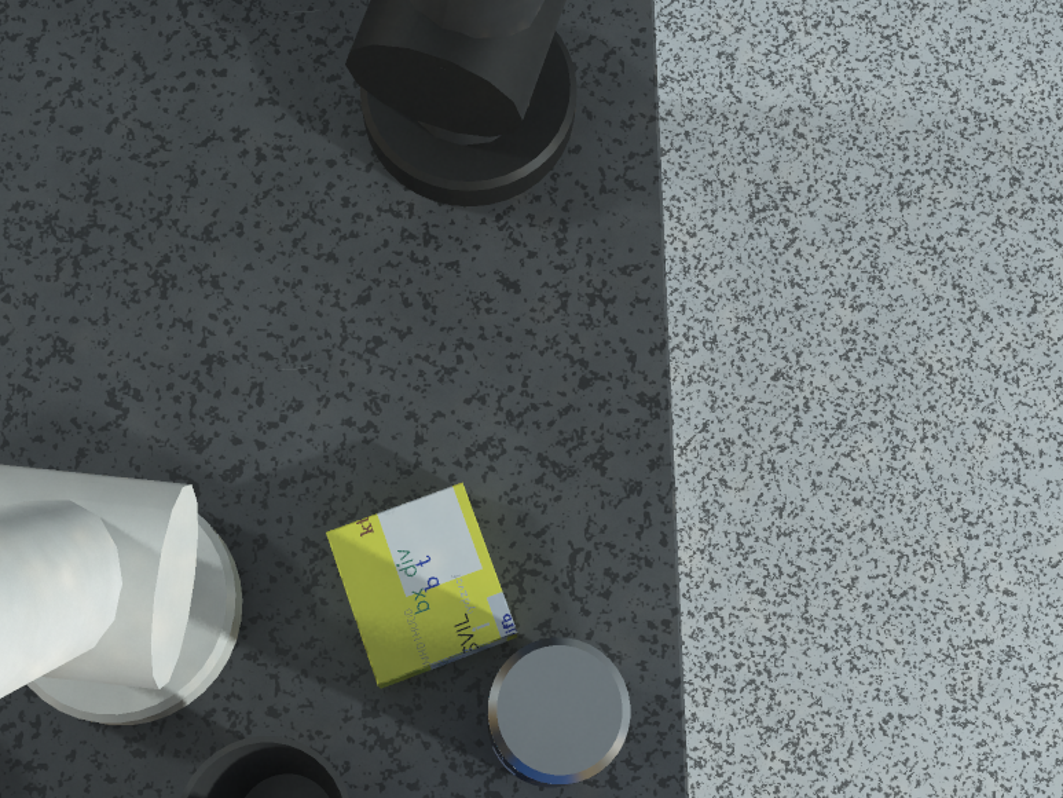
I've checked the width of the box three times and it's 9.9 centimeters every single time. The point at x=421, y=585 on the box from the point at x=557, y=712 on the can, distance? 17.5 centimeters.
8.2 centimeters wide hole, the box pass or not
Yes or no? No.
